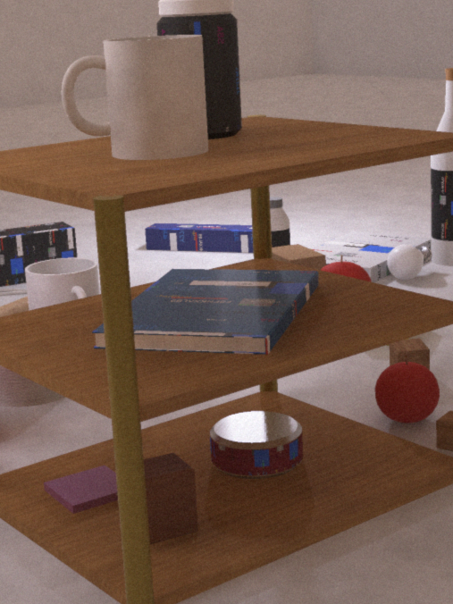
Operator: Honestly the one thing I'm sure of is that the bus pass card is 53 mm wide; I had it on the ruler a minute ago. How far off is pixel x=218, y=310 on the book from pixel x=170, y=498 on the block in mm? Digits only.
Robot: 163
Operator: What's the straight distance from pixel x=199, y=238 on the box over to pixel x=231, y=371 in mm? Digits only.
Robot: 1129
